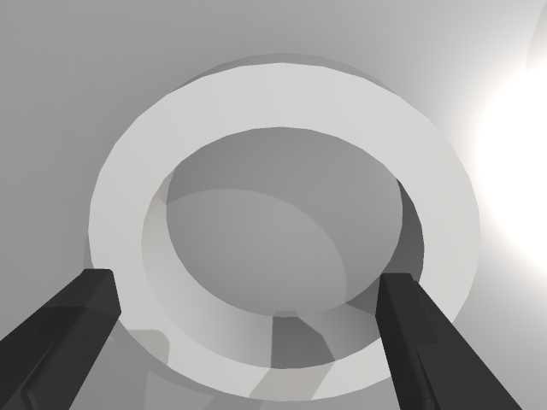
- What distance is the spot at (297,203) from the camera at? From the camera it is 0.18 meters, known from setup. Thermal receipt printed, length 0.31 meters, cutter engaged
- 0.18 meters.
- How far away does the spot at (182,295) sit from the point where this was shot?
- Approximately 0.18 meters.
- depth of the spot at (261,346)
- Approximately 0.19 meters.
